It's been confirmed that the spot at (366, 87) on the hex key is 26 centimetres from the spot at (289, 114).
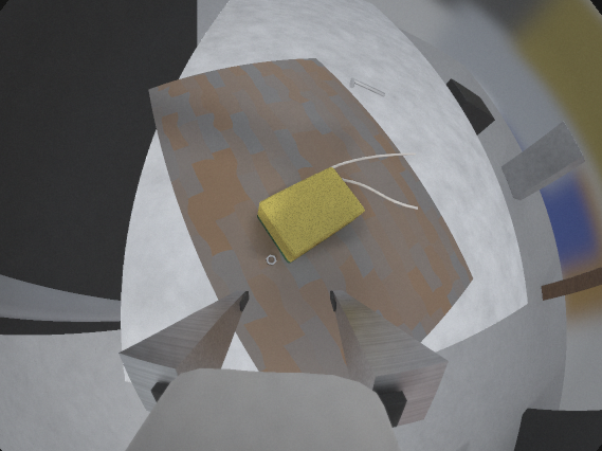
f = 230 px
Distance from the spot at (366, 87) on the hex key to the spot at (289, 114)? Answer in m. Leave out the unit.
0.26
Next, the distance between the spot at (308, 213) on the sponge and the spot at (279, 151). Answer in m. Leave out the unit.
0.138
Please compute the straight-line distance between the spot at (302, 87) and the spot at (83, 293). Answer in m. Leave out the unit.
0.875
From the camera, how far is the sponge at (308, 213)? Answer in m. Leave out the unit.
0.287
